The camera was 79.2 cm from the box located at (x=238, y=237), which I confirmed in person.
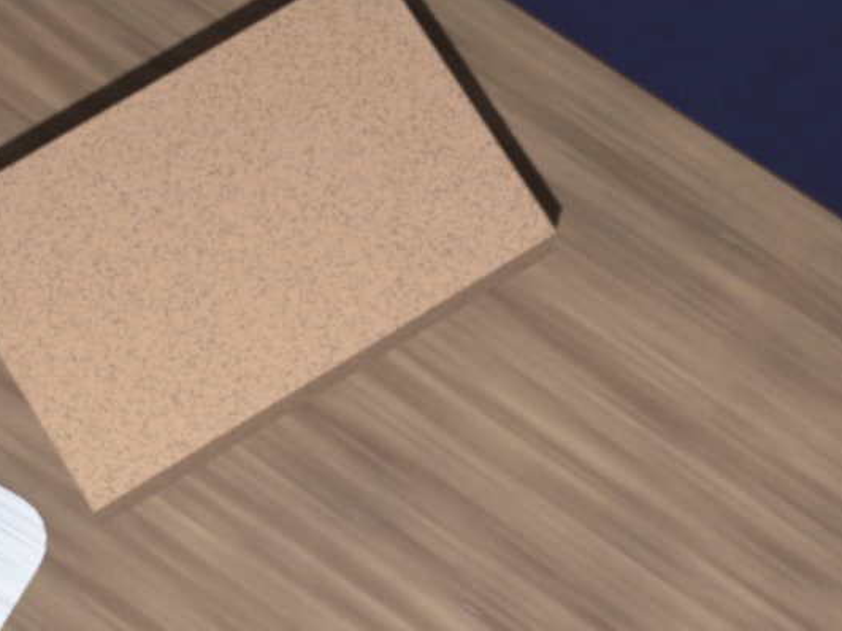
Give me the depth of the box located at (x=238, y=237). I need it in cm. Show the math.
Distance ≈ 79.2 cm, as given
Answer: 79.2 cm
